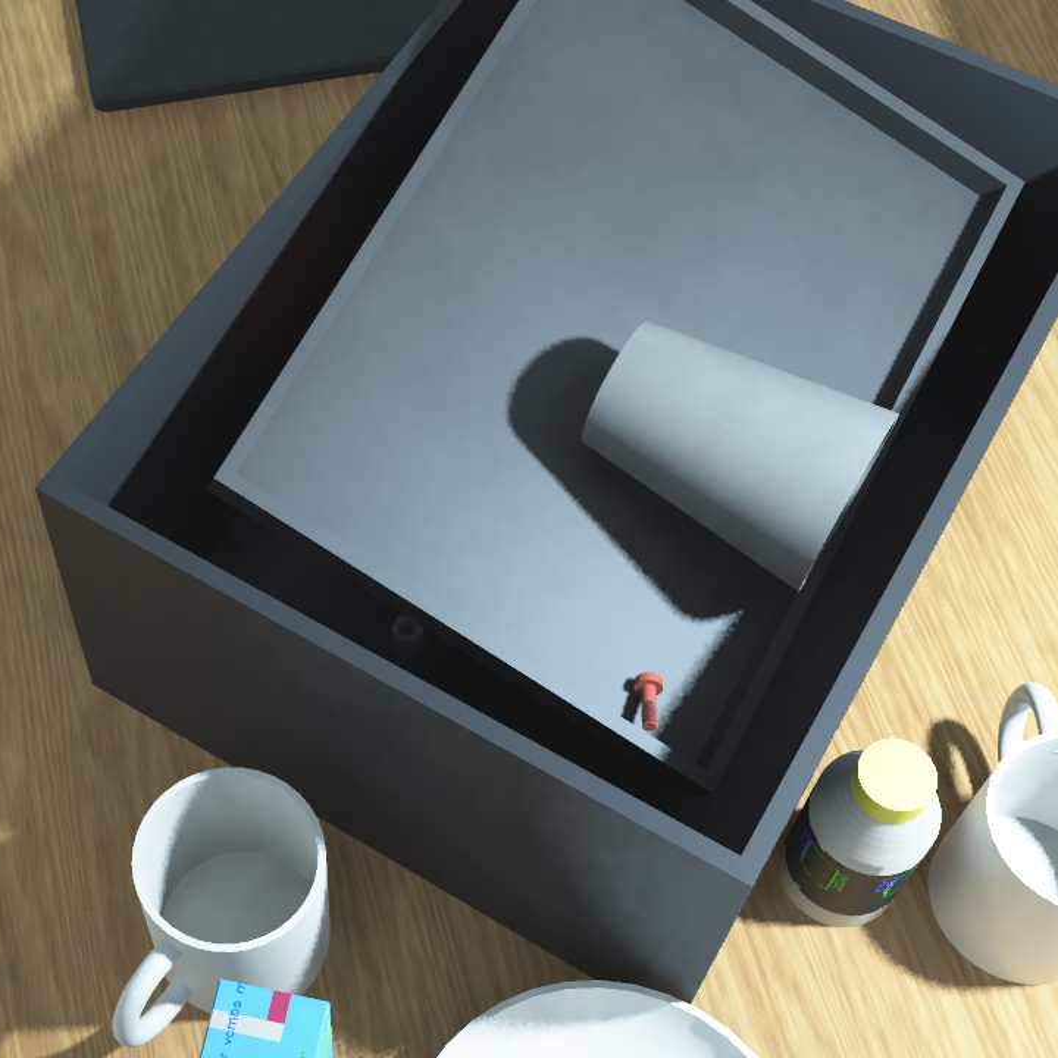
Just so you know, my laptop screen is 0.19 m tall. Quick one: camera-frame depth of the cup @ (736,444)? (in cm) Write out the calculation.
True span: about 6.4 cm
Edges: (686, 514), (769, 366)
Span in pixels = sqrt((769 - 686)^2 + (514 - 366)^2) = 170 px
Focal length: about 1820 px
Depth = focal length * true span / span in pixels = 1820 * 6.4 / 170 = 68.5 cm
